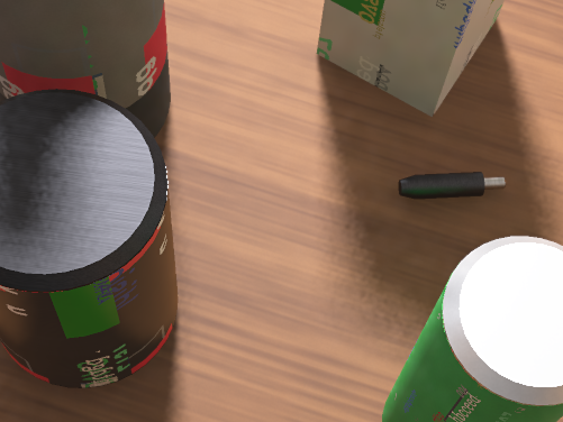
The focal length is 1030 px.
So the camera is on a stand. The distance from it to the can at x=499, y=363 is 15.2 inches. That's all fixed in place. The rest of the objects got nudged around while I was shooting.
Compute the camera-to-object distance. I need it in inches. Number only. 15.2
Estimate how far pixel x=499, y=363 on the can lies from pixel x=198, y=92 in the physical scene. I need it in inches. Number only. 12.5
